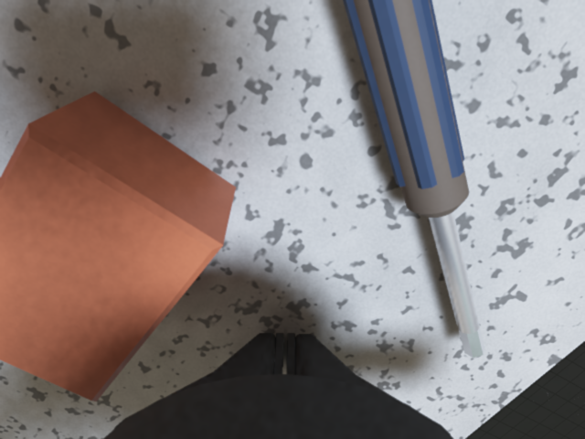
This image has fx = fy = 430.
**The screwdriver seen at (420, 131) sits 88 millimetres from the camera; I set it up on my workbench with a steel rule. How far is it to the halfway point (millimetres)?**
44 millimetres

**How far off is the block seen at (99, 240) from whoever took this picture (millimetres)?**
~79 millimetres

